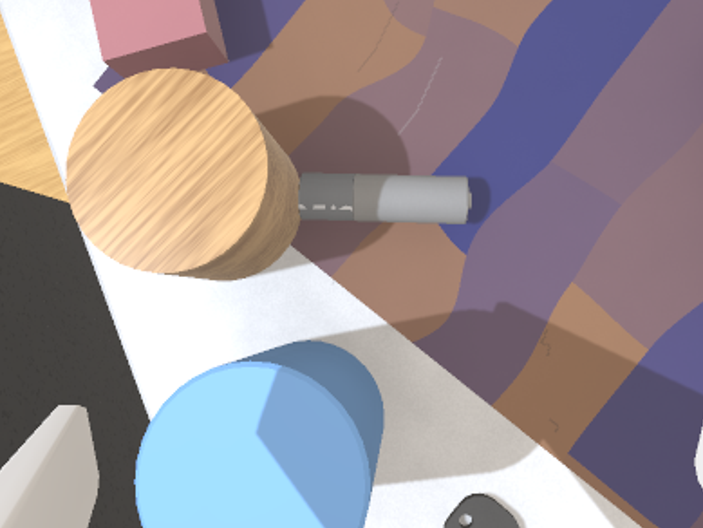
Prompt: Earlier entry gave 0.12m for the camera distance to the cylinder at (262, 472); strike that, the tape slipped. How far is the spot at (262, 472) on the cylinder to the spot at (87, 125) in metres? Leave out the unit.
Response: 0.09

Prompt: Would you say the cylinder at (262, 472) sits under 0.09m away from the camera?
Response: No

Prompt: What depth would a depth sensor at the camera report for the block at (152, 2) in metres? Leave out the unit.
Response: 0.22

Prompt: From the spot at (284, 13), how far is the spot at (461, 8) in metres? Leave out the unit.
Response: 0.06

